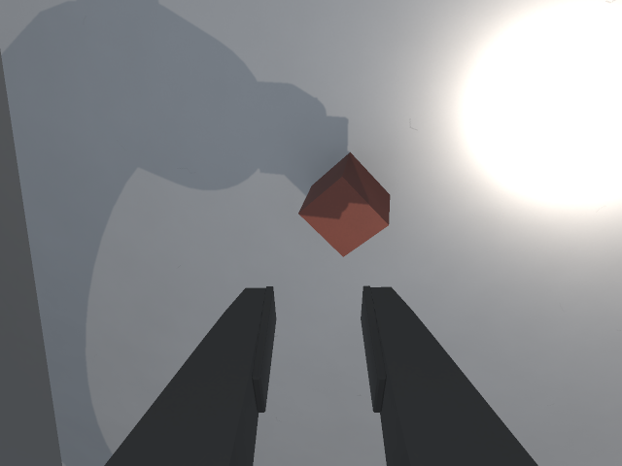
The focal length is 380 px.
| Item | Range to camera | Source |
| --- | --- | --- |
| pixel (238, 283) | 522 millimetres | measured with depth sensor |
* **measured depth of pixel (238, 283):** 522 millimetres
